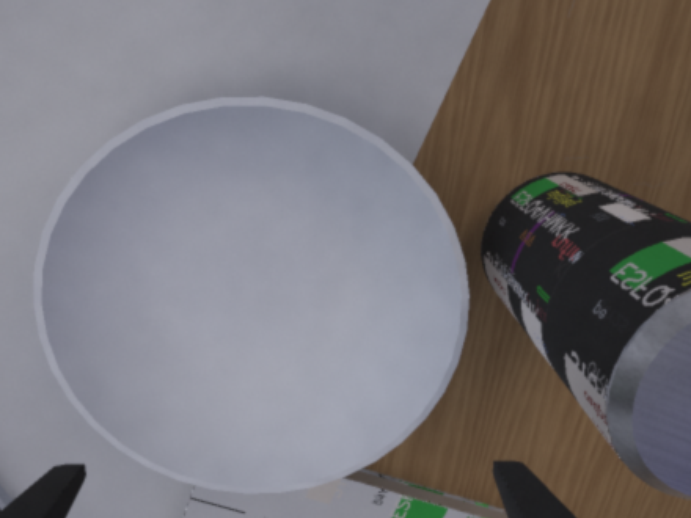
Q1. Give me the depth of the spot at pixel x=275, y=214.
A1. ~9.5 inches

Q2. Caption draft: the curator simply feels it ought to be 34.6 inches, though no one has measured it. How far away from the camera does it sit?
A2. ~9.5 inches

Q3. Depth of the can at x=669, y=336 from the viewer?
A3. ~5.3 inches

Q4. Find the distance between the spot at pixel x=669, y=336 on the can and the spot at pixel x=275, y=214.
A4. ~6.1 inches

